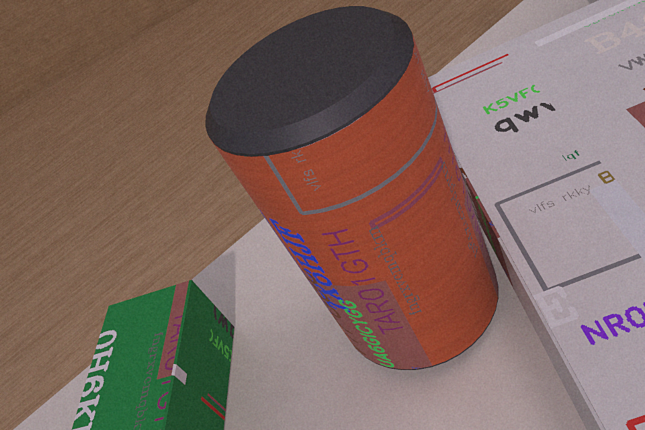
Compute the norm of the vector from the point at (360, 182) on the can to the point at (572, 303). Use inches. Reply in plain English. 3.1 inches or so.
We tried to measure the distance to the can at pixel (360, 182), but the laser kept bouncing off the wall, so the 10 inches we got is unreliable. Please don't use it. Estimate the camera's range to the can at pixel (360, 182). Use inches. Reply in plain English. Roughly 6.3 inches.
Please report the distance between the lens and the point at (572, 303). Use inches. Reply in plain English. Roughly 7.2 inches.
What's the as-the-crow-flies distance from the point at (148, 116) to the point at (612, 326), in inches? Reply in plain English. Close to 98.7 inches.
